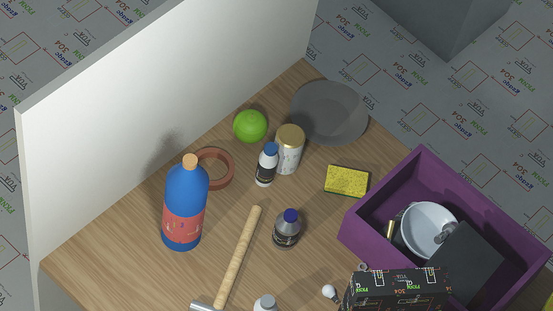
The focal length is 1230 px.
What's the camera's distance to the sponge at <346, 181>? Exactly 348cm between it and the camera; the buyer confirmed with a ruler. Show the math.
Distance = 348.0 cm, as given
No estimate is needed, so the answer is 348.0 cm.
